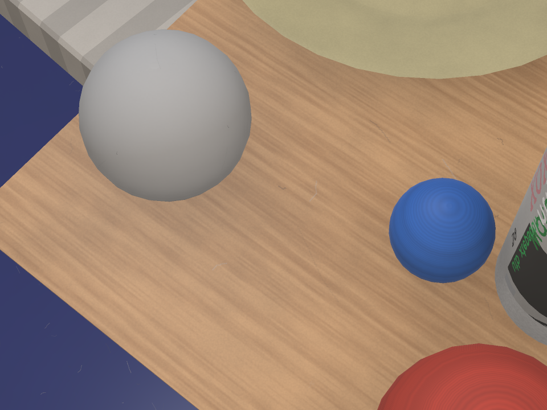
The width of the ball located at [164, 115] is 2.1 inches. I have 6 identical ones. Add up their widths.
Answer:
12.6 inches
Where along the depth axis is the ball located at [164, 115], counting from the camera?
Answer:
11.1 inches
